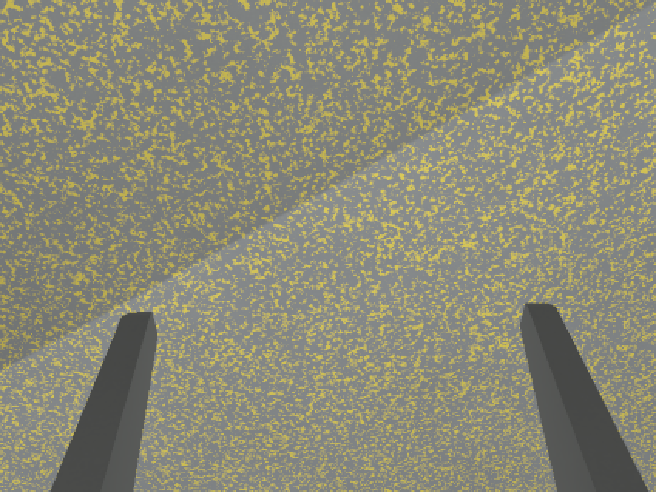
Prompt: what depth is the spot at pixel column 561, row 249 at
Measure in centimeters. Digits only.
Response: 28.1

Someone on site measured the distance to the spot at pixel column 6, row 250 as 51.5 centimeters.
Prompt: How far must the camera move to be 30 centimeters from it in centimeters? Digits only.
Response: 21.5

